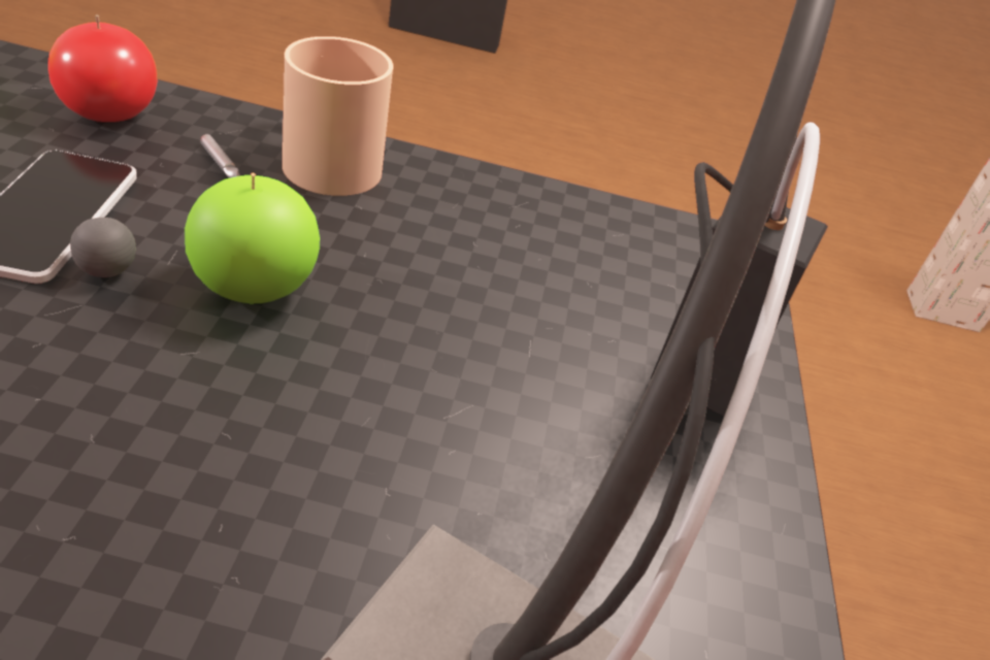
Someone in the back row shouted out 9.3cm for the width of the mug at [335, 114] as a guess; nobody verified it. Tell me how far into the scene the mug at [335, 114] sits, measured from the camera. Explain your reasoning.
Physical size: about 7.7 cm
Endpoints: (284, 114), (387, 118)
Size in pixels = sqrt((387 - 284)^2 + (118 - 114)^2) = 103 px
Focal length: about 860 px
Depth = focal length * physical size / size in pixels = 860 * 7.7 / 103 = 64.3 cm
